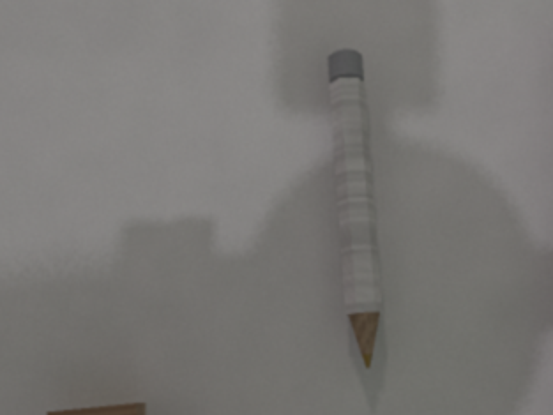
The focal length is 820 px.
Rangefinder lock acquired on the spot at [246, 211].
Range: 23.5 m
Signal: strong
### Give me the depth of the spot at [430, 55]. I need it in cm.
approximately 24.8cm

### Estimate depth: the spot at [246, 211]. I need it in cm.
It looks closer to 23.5cm, so I'd double-check that 23.5 m.

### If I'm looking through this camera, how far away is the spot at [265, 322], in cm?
approximately 22.8cm

